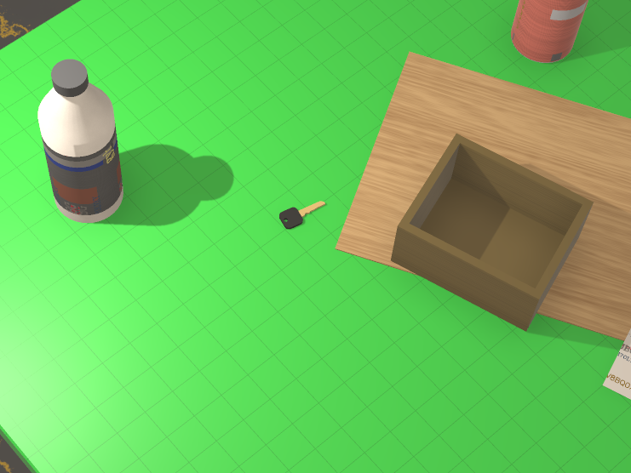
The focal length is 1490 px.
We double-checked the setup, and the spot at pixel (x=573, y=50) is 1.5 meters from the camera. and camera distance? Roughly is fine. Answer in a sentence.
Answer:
The stated value is 1.5 meters.
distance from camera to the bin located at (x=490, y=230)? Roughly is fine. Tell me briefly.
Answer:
1.4 meters from the camera.
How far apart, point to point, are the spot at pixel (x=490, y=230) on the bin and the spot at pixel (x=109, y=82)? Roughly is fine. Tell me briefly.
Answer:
0.4 meters
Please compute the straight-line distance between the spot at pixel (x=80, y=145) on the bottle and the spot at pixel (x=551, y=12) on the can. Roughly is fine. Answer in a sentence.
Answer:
I get 0.5 meters.
